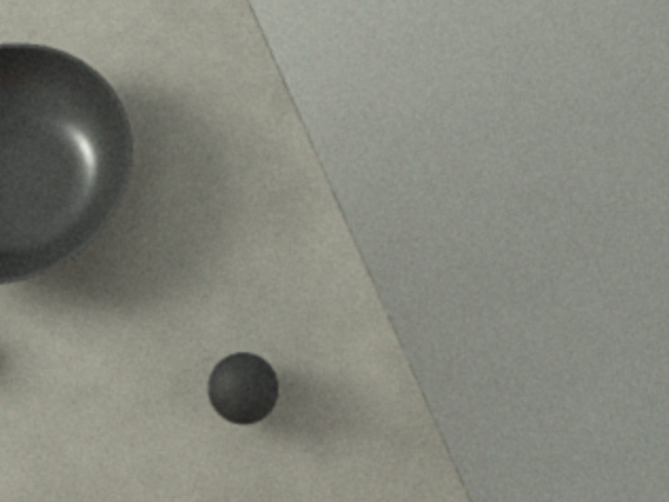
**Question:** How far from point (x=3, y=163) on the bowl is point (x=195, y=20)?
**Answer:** 16.2 cm.

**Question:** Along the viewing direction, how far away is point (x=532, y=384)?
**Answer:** 131 cm.

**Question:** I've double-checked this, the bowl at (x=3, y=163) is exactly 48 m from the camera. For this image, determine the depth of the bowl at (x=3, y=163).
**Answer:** It looks closer to 48.2 cm, so I'd double-check that 48 m.

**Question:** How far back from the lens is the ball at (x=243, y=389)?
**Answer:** 41.9 cm.

